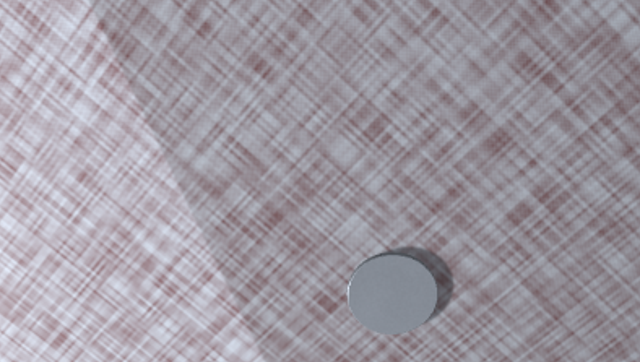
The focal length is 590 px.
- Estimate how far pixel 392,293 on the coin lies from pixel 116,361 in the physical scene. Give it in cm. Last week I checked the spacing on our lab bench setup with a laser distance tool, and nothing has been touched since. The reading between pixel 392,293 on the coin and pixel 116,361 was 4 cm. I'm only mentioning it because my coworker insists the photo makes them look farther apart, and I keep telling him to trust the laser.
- 4 cm
